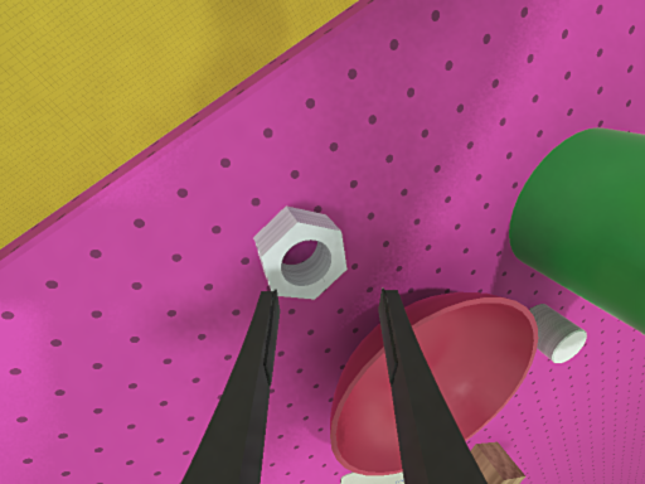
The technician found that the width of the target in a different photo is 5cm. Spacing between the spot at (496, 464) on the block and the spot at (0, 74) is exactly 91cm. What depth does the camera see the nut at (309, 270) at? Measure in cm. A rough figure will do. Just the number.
12
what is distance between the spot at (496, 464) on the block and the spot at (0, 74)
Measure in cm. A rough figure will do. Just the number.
91
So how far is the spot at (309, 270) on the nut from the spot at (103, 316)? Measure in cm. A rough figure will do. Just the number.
7
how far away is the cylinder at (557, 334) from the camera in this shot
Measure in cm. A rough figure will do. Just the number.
17
